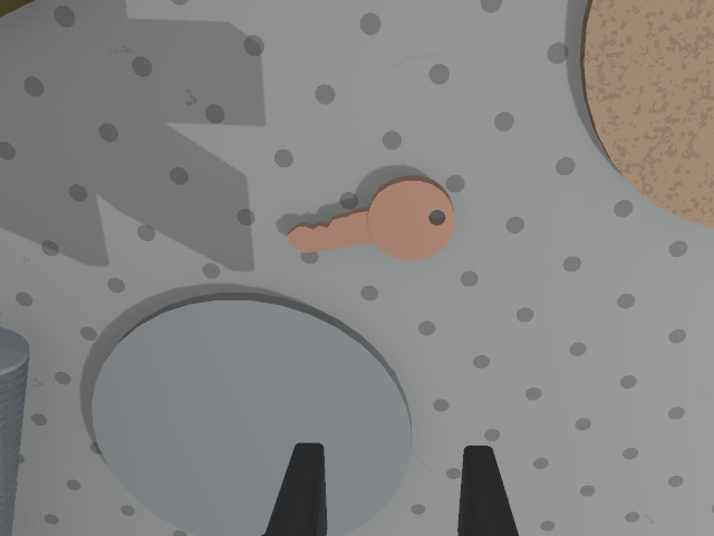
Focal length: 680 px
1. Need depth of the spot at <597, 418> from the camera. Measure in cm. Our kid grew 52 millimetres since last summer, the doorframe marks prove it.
Looks like 18.7 centimetres.
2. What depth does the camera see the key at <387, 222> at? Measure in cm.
Somewhere near 16.1 centimetres.
